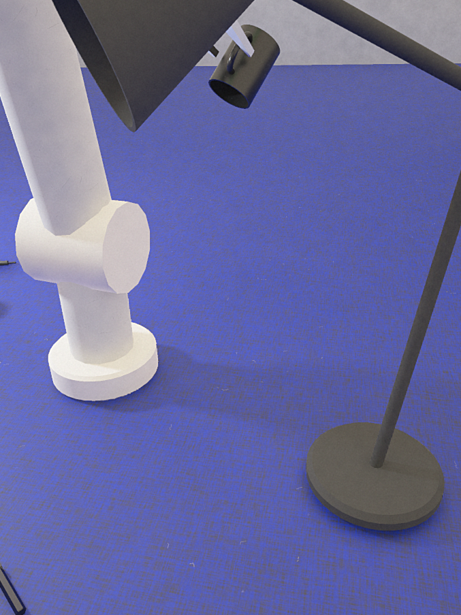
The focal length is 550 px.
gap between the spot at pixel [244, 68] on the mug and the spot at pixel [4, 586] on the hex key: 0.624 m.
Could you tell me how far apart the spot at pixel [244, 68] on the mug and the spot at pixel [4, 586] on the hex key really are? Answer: 0.624 m.
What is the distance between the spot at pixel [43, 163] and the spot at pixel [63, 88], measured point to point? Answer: Roughly 0.056 m.
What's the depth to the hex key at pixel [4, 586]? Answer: Roughly 0.338 m.
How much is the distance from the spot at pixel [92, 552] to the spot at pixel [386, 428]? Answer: Roughly 0.214 m.
